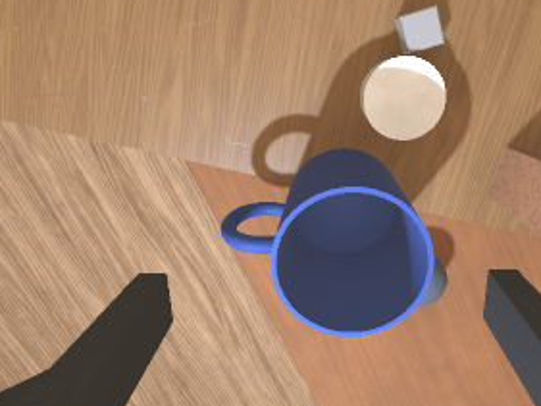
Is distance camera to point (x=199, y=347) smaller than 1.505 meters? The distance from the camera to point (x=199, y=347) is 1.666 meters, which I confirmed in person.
No

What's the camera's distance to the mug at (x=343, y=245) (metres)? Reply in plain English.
The distance between the lens and the mug at (x=343, y=245) is 0.416 meters.

